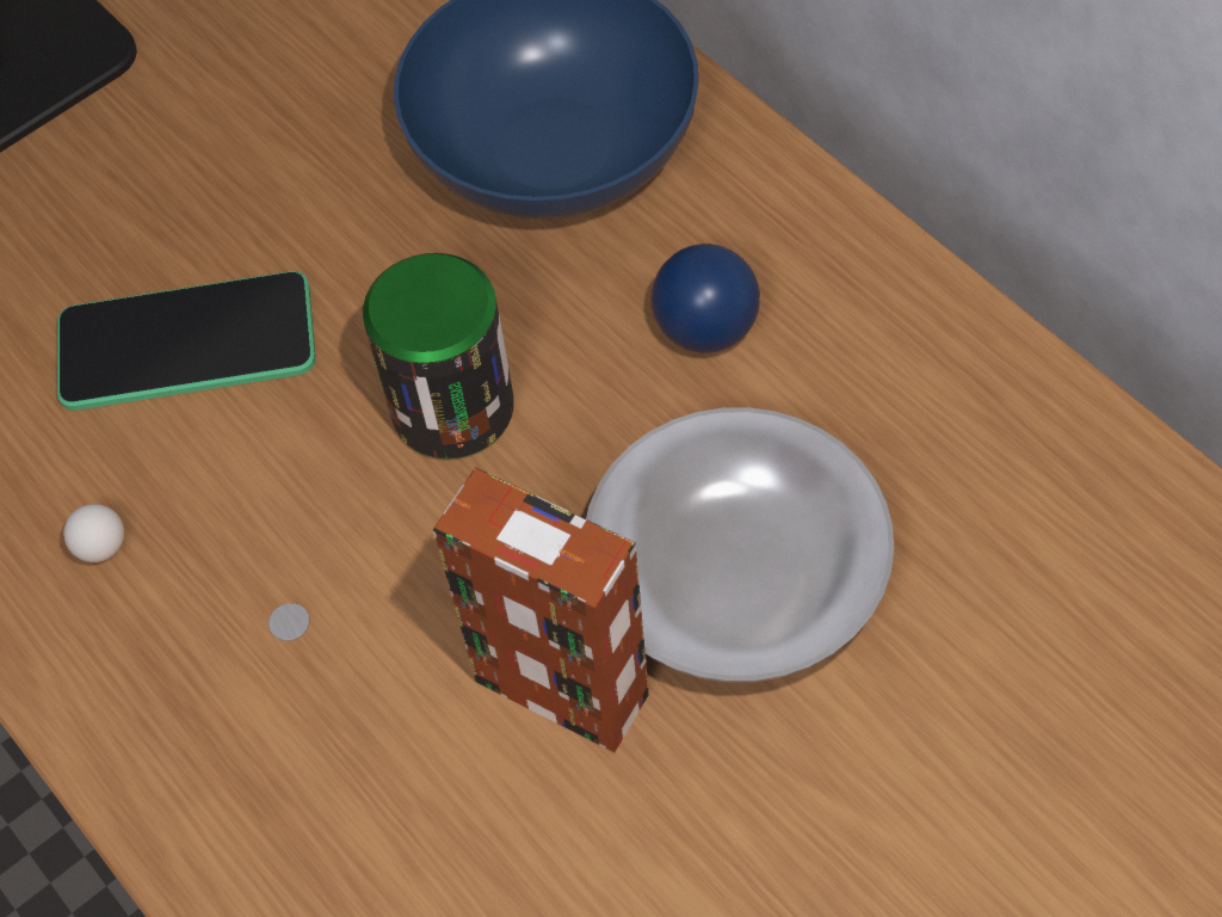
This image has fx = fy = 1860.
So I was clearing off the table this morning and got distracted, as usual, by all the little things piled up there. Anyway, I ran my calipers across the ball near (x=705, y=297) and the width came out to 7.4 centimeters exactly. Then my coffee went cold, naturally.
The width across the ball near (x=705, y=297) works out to 7.4 centimeters.
